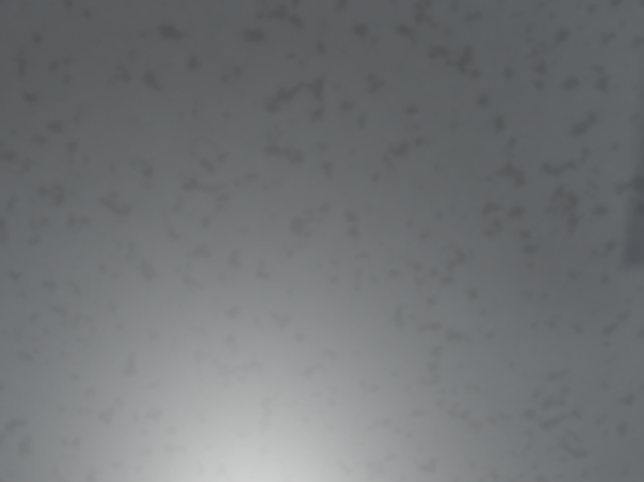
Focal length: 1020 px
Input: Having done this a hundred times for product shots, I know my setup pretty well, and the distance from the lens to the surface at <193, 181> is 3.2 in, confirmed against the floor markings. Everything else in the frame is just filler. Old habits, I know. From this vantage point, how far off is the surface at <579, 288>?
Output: ~3.6 in.
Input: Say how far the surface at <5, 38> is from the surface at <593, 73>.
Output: ~1.8 in.
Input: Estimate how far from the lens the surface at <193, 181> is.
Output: 3.2 in.
